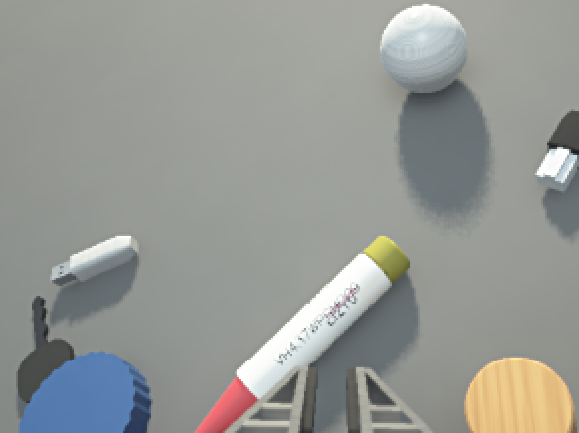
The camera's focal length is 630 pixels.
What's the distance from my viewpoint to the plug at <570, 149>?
25 cm
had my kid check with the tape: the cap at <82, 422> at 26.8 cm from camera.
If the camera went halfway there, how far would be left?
13.4 cm
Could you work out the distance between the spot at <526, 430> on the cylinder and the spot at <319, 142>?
19.3 cm
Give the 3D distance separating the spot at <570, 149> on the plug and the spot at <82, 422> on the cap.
22.7 cm
